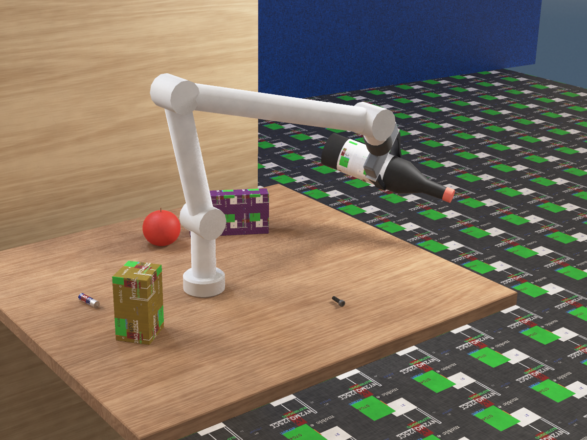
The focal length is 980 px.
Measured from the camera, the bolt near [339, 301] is 187 cm away.
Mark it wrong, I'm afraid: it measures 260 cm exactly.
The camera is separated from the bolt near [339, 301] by 260 cm.
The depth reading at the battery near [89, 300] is 258 cm.
